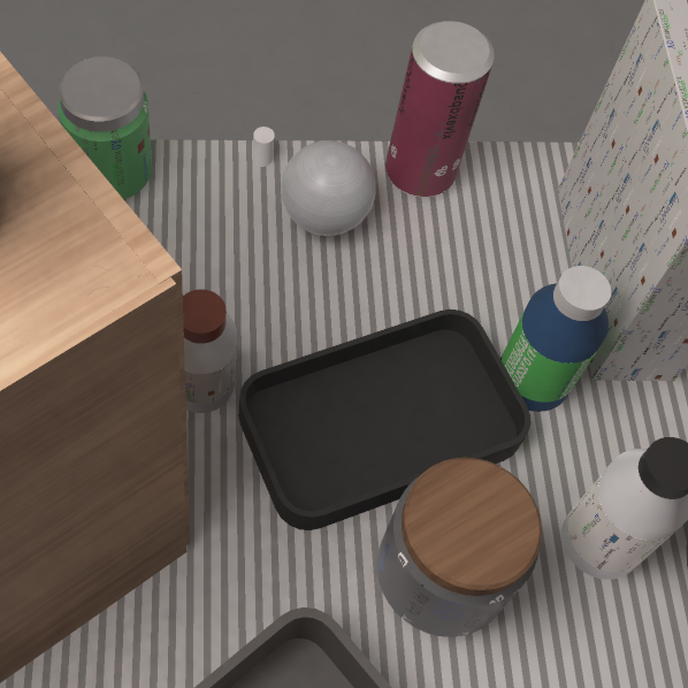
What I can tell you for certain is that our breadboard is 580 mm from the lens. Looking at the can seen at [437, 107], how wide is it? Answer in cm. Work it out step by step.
Depth ≈ 75.4 cm
Edges: (400, 97), (473, 120)
Size in pixels = √((473 − 400)² + (120 − 97)²) = 77 px
Focal length ≈ 1120 px
True size = depth × size in pixels / focal length = 75.4 × 77 / 1120 = 5.2 cm
